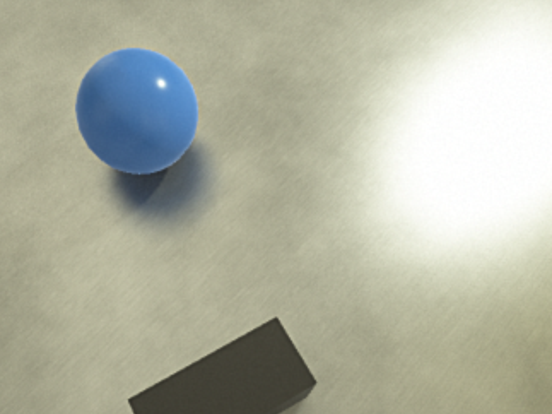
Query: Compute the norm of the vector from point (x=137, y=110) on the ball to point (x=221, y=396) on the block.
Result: Roughly 133 mm
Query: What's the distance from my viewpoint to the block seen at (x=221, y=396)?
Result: Roughly 194 mm
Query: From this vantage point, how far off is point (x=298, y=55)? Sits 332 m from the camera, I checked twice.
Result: That 332 m doesn't fit this picture. I'd estimate 332 mm.
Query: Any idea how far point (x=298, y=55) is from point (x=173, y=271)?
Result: Roughly 157 mm
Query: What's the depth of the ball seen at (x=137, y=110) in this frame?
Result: Roughly 241 mm
